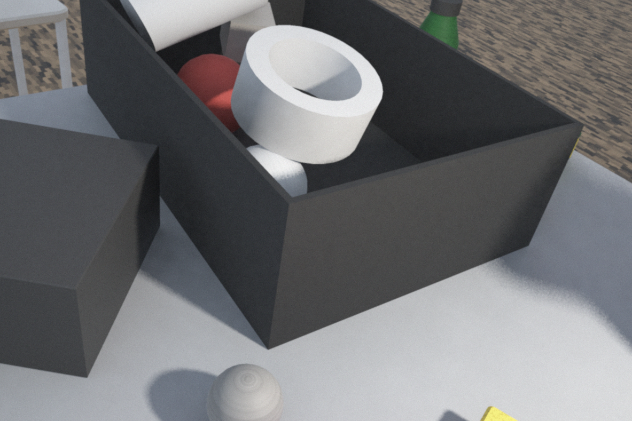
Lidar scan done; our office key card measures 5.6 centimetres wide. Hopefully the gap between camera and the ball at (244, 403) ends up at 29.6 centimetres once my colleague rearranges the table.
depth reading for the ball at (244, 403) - 32.4 centimetres
